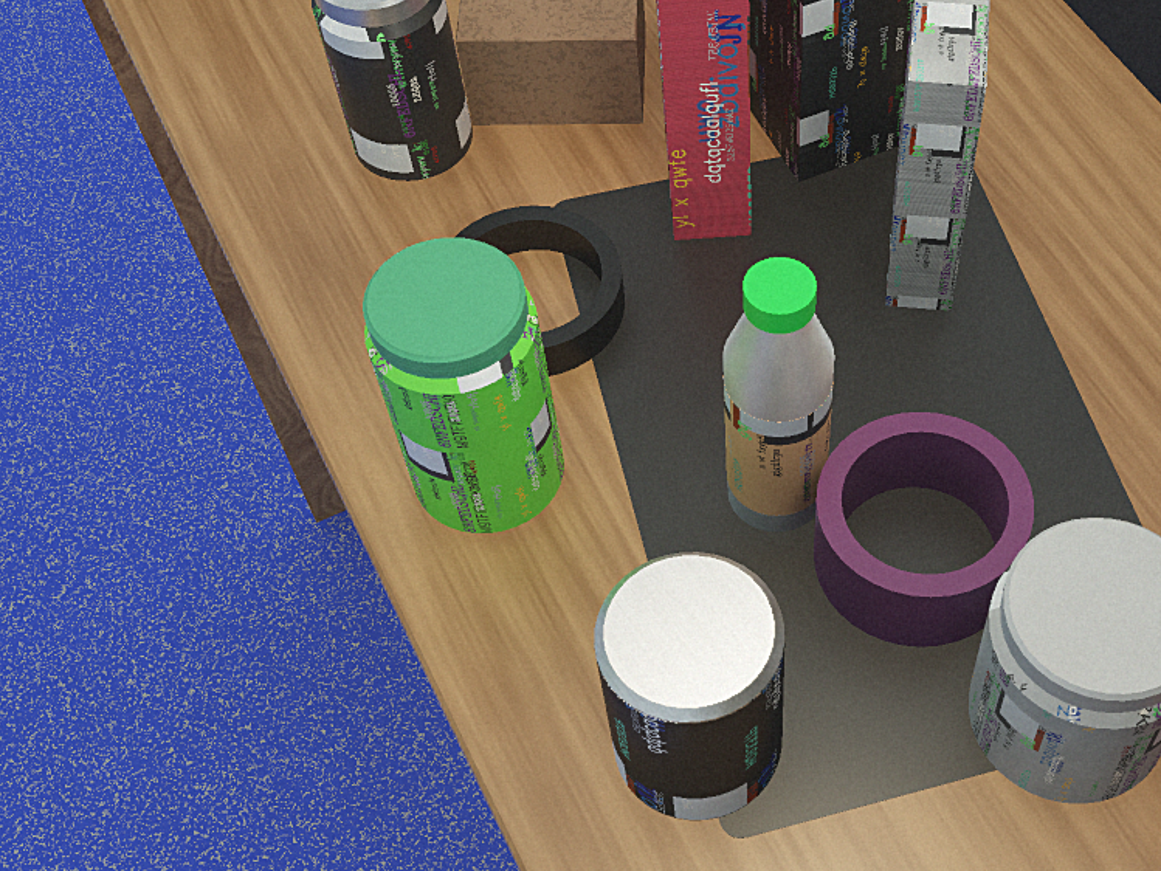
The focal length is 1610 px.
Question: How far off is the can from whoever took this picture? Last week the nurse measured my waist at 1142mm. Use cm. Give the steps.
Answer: Real span ~ 7.0 cm
Opposite edges: (602, 685), (783, 685)
Span in pixels = 783 - 602 = 181 px
Distance from the camera = focal length * real span / span in pixels = 1610 * 7.0 / 181 = 62.3 cm
